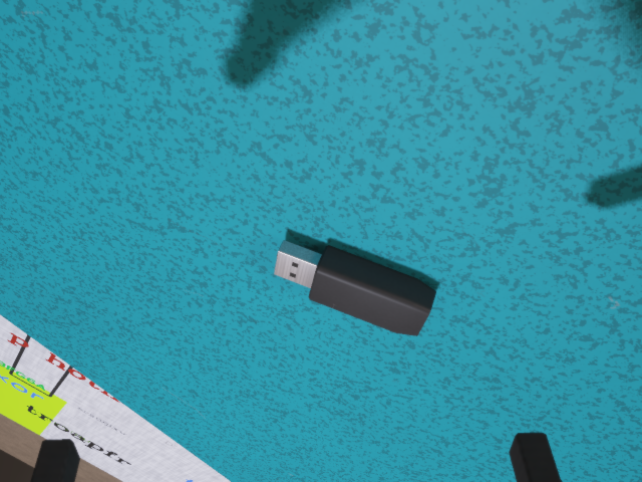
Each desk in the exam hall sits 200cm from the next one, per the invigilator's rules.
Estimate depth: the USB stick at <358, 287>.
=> 18.6cm.
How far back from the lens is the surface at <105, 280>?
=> 25.5cm.
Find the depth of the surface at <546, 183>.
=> 15.1cm.
